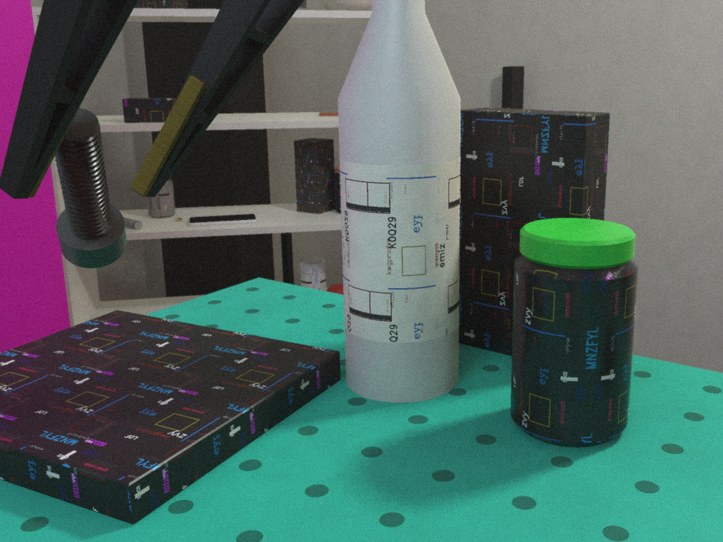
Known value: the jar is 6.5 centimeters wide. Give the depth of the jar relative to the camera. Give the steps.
Actual span ≈ 6.5 cm, as given
Edge pixels: (513, 330), (633, 334)
Span in pixels = √((633 − 513)² + (334 − 330)²) = 120 px
Focal length ≈ 770 px
Distance from the camera = focal length × actual span / span in pixels = 770 × 6.5 / 120 = 41.7 cm
